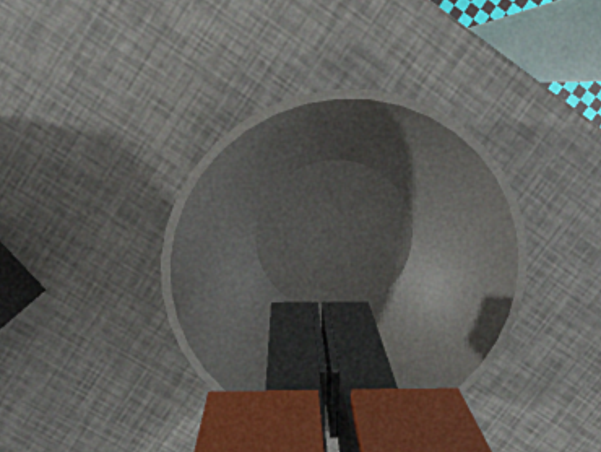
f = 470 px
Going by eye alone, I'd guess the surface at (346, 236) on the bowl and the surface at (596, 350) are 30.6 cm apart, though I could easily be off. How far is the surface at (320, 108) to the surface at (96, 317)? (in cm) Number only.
13.4
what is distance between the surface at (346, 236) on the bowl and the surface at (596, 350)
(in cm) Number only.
13
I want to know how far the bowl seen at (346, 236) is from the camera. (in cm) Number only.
19.9
